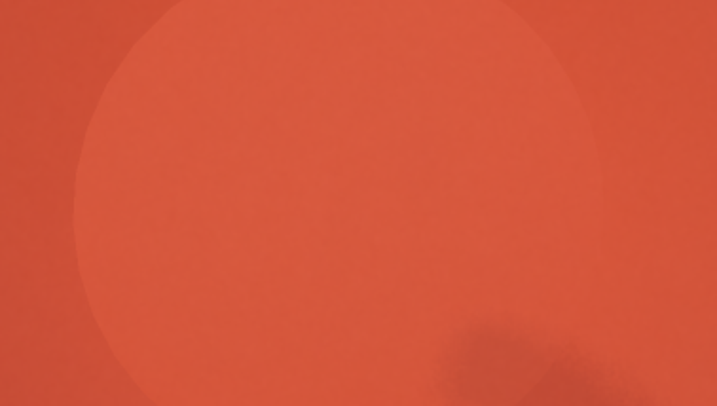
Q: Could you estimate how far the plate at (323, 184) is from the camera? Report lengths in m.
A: About 0.138 m.
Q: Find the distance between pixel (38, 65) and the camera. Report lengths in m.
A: About 0.127 m.
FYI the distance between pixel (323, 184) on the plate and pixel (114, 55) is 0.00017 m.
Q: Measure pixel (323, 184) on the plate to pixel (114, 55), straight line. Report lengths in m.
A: Roughly 0.037 m. The 0.00017 m figure must have the wrong number or unit.
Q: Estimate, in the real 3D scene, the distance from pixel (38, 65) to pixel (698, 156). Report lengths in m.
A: About 0.101 m.
